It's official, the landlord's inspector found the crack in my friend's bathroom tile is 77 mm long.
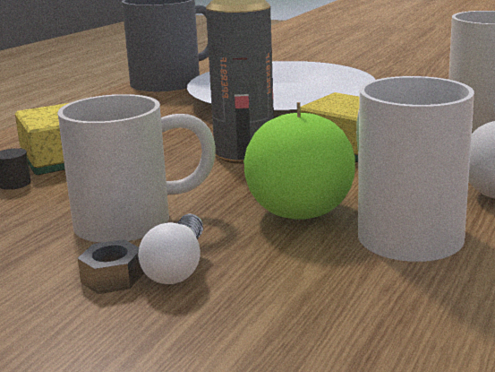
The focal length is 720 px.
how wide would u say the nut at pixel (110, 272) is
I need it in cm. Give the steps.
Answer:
Distance from the camera ≈ 42.4 cm
Opposite edges: (80, 271), (139, 262)
Apparent size = √((139 − 80)² + (271 − 262)²) = 60 px
Actual size = distance from the camera × apparent size / focal length = 42.4 × 60 / 720 = 3.5 cm
